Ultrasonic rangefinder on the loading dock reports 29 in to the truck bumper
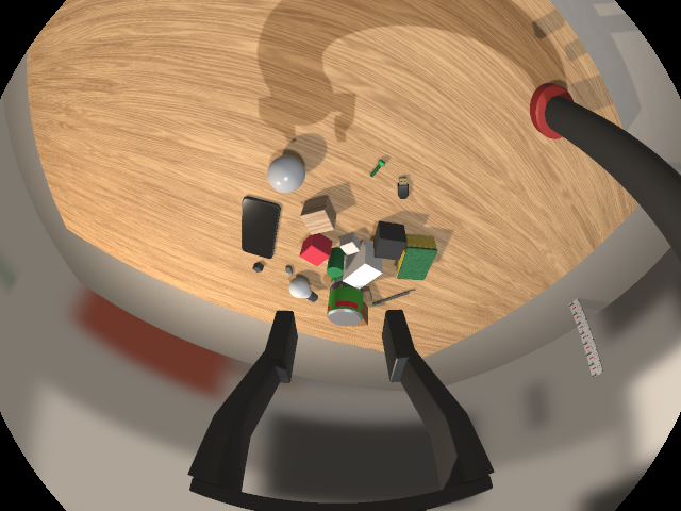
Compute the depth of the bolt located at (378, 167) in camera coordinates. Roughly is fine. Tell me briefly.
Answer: The depth of the bolt located at (378, 167) is 13 in.
